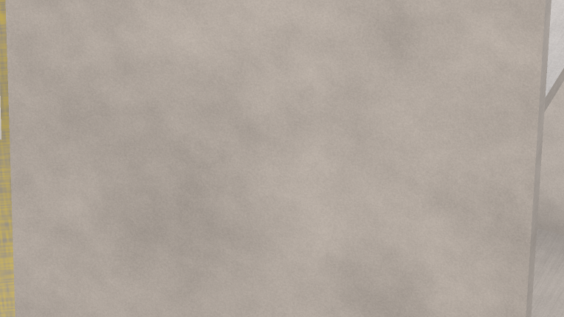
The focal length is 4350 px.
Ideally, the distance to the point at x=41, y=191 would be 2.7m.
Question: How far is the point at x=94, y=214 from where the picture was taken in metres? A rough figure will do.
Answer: 1.9m

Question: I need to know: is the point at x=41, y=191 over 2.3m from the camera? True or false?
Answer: false

